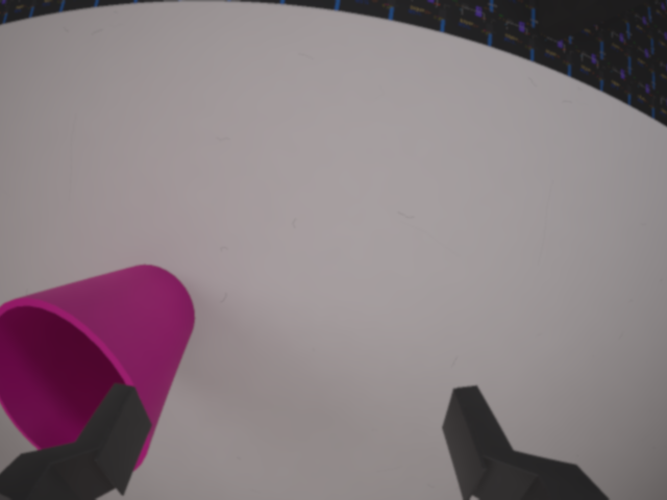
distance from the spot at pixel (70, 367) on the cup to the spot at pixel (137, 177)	11.5 cm
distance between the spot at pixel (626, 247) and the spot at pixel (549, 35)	120.3 cm
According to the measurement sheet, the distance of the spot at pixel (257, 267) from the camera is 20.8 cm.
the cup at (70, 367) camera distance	15.7 cm
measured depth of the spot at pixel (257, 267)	20.8 cm
